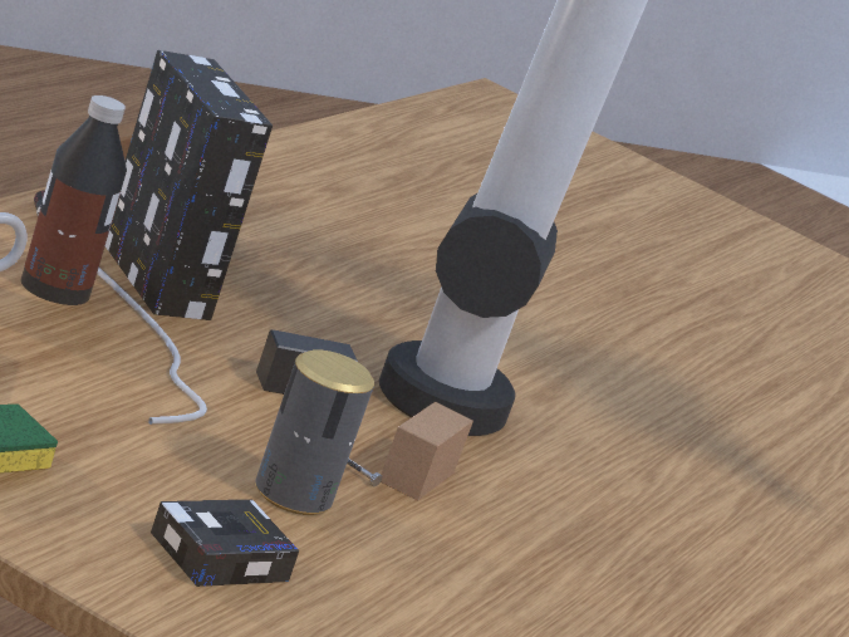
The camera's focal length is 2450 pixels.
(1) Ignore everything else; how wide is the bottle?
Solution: 0.06 metres
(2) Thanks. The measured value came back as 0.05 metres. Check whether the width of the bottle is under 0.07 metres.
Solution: yes
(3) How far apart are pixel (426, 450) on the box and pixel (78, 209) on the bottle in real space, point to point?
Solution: 0.31 metres
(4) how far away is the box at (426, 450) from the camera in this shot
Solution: 1.68 metres
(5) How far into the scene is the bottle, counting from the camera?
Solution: 1.74 metres
